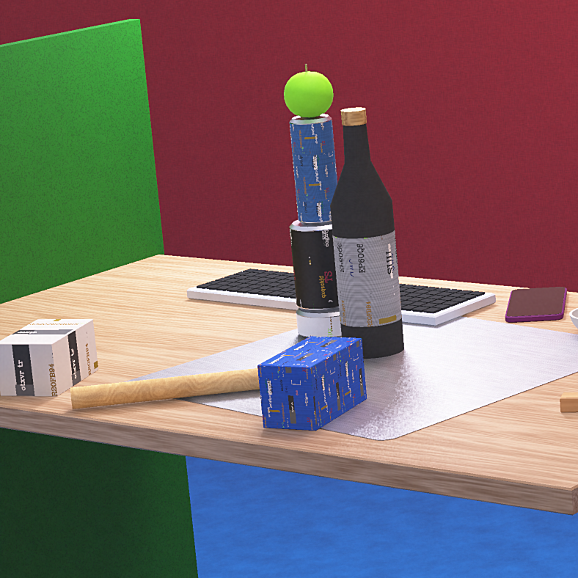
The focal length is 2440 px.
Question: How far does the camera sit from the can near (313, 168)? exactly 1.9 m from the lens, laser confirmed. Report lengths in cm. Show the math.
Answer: Distance from the camera ≈ 190.0 cm (given)
There's nothing to calculate: the depth is 190.0 cm.
